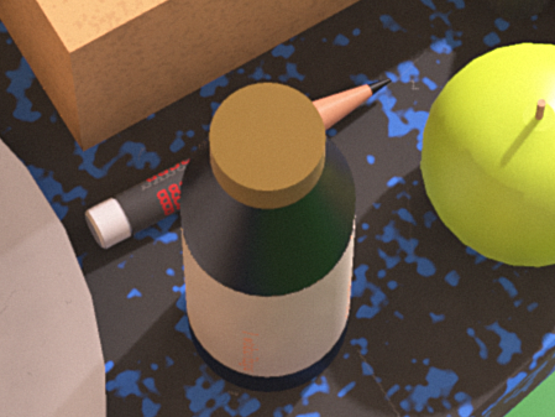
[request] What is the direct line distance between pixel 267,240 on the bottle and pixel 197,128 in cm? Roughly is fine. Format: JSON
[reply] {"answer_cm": 14}
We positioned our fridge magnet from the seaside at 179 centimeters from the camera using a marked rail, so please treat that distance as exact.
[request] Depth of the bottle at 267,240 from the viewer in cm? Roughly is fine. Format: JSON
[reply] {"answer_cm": 91}
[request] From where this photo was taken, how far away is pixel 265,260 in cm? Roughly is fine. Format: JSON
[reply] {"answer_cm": 92}
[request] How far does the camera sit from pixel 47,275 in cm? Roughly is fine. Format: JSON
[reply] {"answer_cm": 102}
